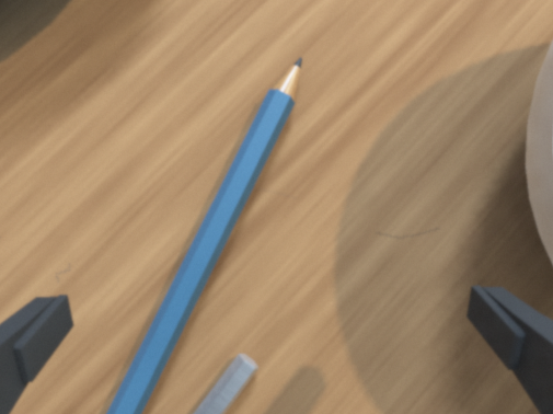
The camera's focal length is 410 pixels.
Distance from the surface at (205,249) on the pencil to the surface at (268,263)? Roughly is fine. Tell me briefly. roughly 2 cm
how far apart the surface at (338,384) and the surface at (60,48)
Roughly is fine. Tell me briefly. Straight line: 13 cm.
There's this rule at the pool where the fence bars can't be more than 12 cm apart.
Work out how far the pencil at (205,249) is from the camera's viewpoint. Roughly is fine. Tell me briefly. Somewhere near 11 cm.
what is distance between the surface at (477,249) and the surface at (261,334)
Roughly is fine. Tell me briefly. About 7 cm apart.
